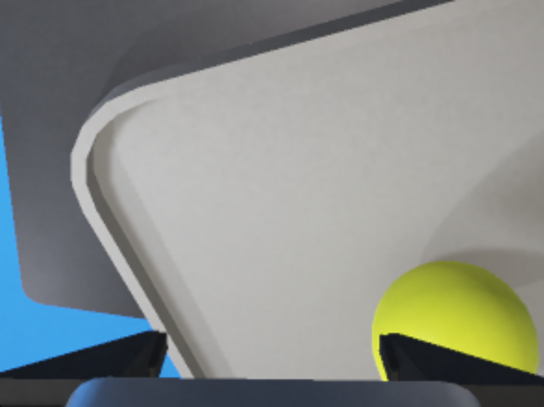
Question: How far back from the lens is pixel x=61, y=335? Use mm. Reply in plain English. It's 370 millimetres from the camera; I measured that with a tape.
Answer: It's 370 millimetres.

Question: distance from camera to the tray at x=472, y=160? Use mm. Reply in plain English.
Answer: Depth: 273 millimetres.

